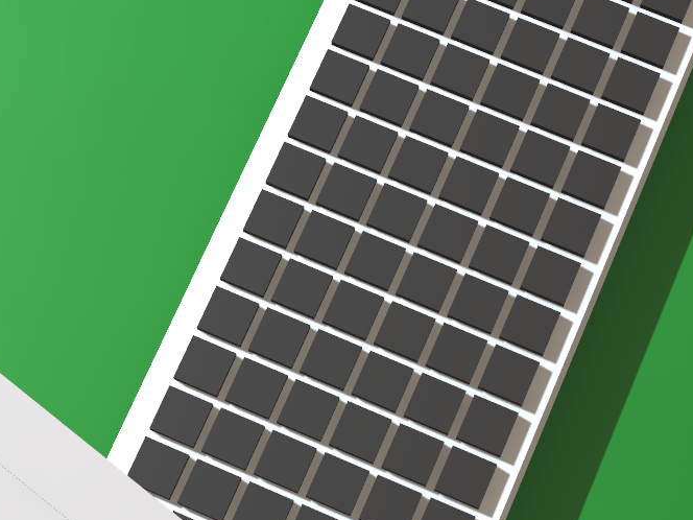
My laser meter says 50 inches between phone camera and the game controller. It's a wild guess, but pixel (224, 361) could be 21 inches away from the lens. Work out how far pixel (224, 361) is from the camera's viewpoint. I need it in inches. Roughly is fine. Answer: 27 inches.
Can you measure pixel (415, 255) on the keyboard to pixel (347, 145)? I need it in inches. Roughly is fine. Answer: 2 inches.
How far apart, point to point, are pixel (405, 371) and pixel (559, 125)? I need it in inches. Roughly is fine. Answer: 4 inches.
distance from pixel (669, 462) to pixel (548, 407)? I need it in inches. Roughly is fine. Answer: 2 inches.
